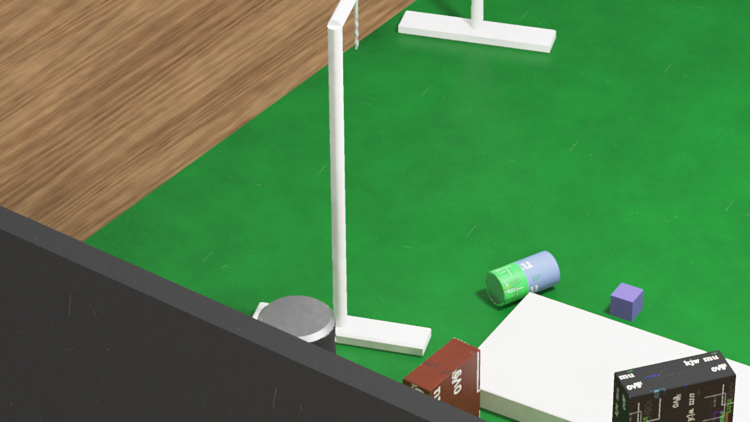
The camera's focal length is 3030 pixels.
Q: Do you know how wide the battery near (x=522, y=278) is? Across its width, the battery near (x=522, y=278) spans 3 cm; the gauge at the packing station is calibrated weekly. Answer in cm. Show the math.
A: Real size = 3.0 cm (from the question)
There's nothing to calculate: the width is 3.0 cm.
